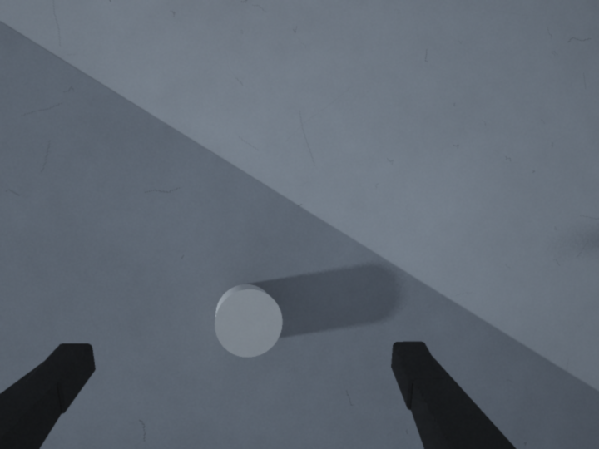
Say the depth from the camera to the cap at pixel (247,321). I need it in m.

0.16 m.

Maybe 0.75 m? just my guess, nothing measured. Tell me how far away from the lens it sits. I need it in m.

0.16 m.

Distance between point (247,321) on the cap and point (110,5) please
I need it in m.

0.145 m.

